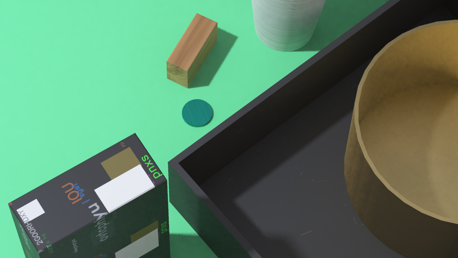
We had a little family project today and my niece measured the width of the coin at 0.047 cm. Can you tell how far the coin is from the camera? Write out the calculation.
0.047 cm can't be right, so I'll go by the picture.
Real size ~ 2.5 cm
Endpoints: (182, 113), (212, 113)
Size in the image = 212 - 182 = 30 px
Focal length ~ 1290 px
Depth = focal length * real size / size in the image = 1290 * 2.5 / 30 = 107.5 cm
